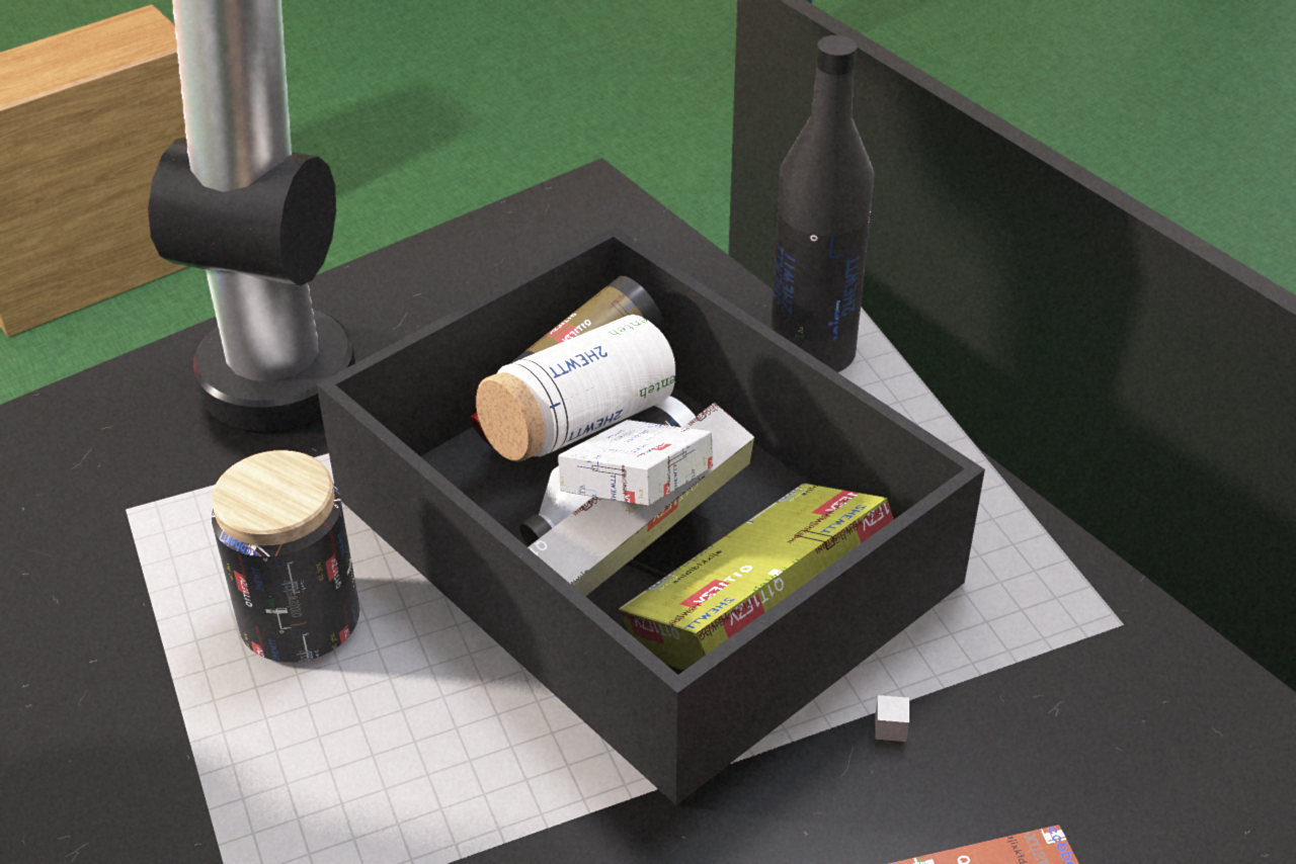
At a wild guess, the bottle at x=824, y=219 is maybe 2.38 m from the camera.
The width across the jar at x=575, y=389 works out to 0.07 m.
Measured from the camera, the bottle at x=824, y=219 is 1.36 m away.
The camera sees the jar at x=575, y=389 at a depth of 1.23 m.
